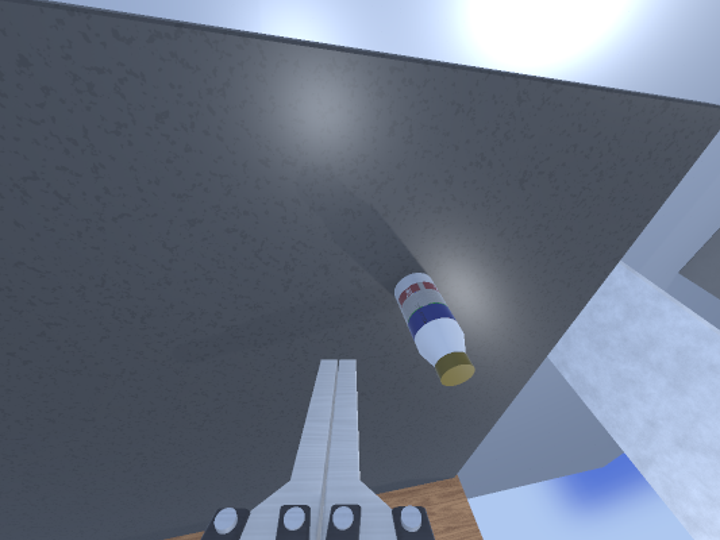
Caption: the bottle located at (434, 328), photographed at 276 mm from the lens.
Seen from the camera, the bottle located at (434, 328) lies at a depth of 276 mm.
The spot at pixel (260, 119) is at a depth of 221 mm.
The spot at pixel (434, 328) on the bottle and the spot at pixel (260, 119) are 211 mm apart.
